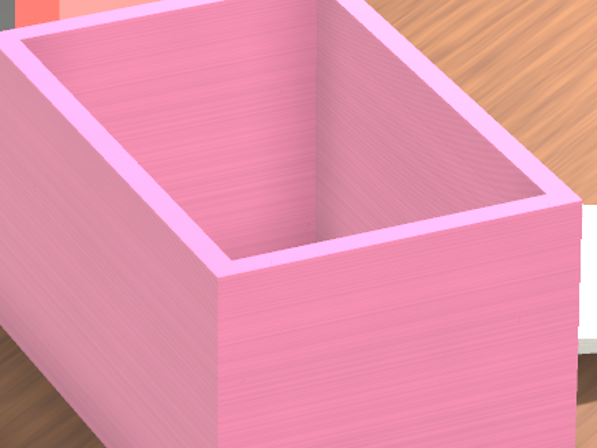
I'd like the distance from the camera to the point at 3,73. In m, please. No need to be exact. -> 3 m
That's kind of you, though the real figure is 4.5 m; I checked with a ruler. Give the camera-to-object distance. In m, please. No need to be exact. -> 4.5 m
